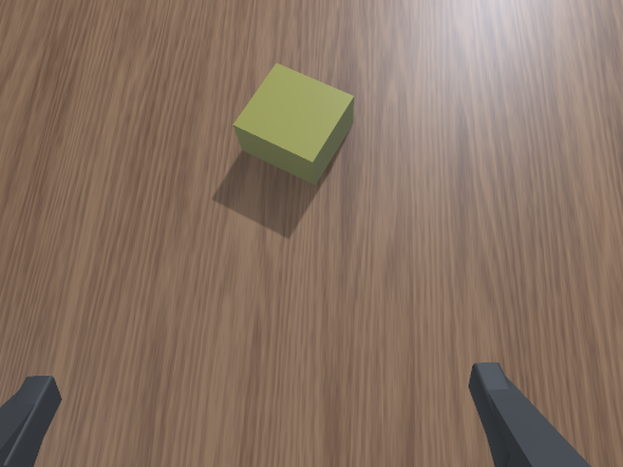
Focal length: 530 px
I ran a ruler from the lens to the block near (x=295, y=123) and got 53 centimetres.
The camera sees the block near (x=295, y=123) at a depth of 53 centimetres.
